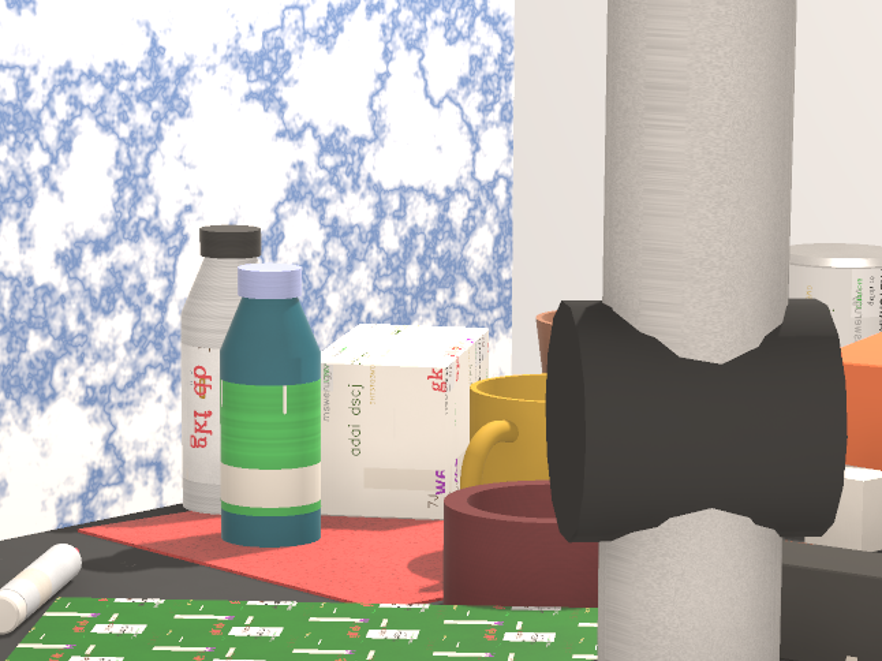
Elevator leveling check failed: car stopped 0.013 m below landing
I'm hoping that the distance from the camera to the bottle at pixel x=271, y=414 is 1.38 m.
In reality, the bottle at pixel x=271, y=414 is 0.05 m wide.
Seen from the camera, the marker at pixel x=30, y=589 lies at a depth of 1.54 m.
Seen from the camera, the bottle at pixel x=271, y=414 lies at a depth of 1.68 m.
